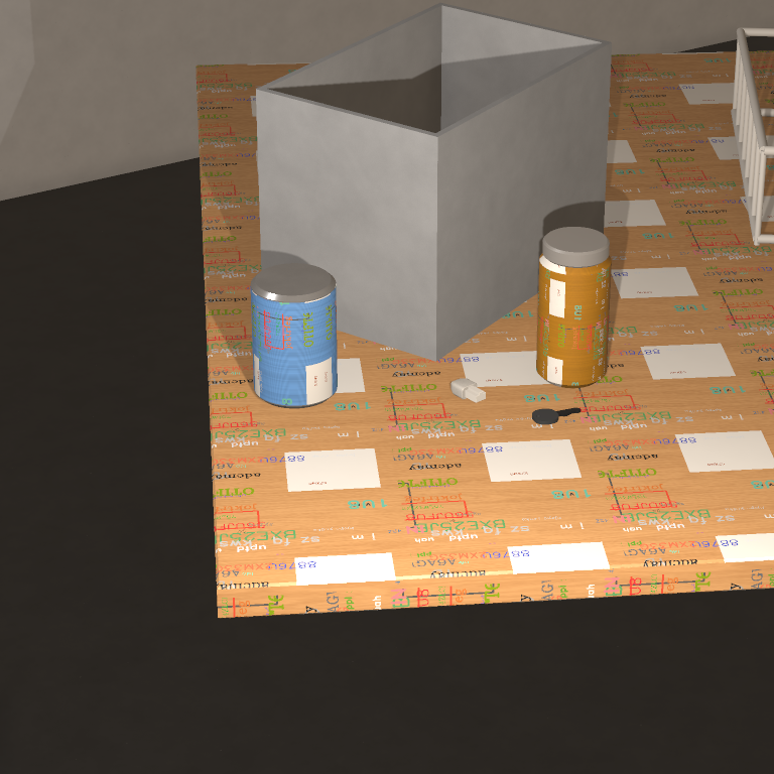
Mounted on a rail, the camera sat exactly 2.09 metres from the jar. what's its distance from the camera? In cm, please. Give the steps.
Depth: about 209.0 cm, as given
So the depth is 209.0 cm.
